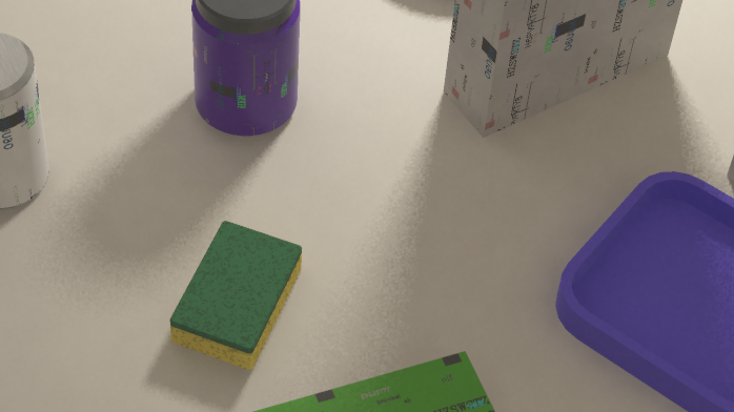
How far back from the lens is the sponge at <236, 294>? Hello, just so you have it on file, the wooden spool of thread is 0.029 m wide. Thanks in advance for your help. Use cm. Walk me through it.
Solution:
True size ≈ 6.3 cm
Endpoints: (194, 273), (277, 314)
Apparent size = √((277 − 194)² + (314 − 273)²) = 93 px
Focal length ≈ 1610 px
Depth = focal length × true size ÷ apparent size = 1610 × 6.3 ÷ 93 = 109.1 cm
